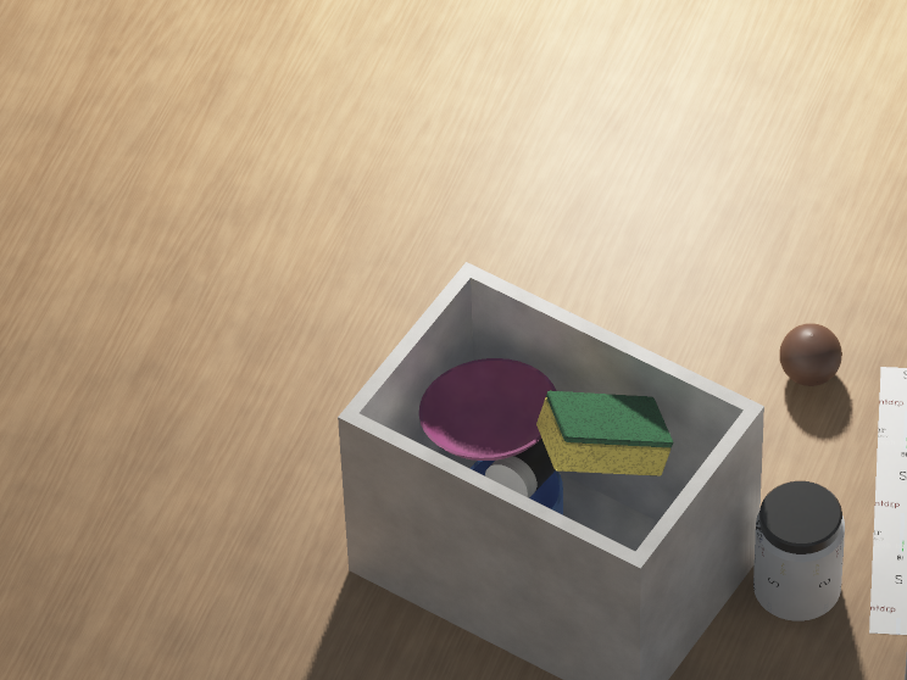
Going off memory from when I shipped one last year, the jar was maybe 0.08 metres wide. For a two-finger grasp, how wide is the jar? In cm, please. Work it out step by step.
Depth ≈ 430.8 cm
Edges: (754, 549), (842, 553)
Apparent span = √((842 - 754)² + (553 - 549)²) = 88 px
Focal length ≈ 5000 px
True span = depth · apparent span / focal length = 430.8 · 88 / 5000 = 7.6 cm
